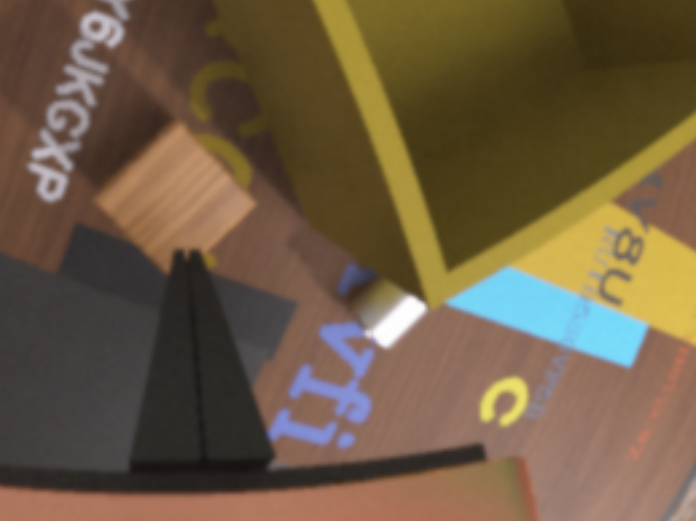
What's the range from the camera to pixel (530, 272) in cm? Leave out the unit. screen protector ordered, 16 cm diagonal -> 20.9
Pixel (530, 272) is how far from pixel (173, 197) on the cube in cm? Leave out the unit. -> 13.2
